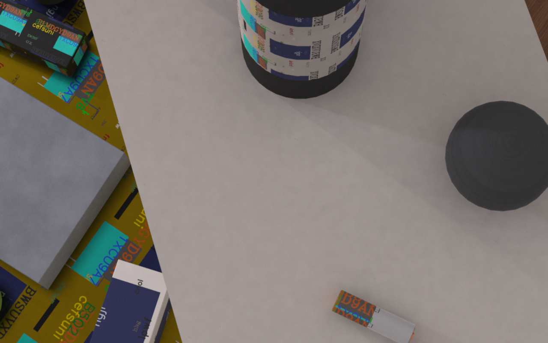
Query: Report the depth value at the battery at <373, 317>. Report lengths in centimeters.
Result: 71.7 cm.
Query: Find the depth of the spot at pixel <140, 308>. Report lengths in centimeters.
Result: 127.9 cm.
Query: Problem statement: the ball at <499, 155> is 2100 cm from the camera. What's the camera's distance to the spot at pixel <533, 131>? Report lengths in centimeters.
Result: 69.2 cm.
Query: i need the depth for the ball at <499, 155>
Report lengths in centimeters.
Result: It looks closer to 68.6 cm, so I'd double-check that 2100 cm.
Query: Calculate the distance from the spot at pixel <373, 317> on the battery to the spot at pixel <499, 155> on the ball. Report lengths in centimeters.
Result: 12.4 cm.
